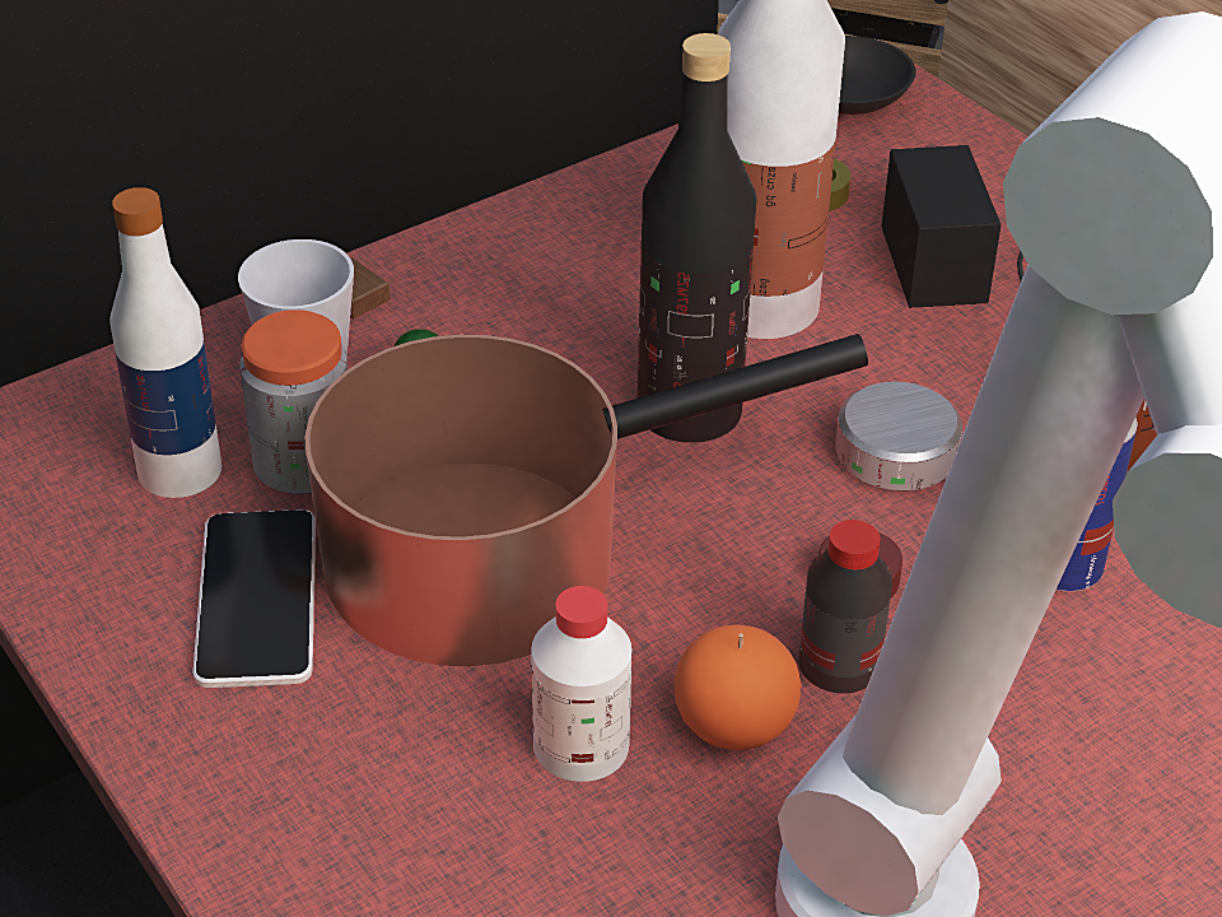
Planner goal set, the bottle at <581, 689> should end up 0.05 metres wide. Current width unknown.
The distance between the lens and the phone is 1.41 metres.
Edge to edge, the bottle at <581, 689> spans 0.06 metres.
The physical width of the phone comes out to 0.08 metres.
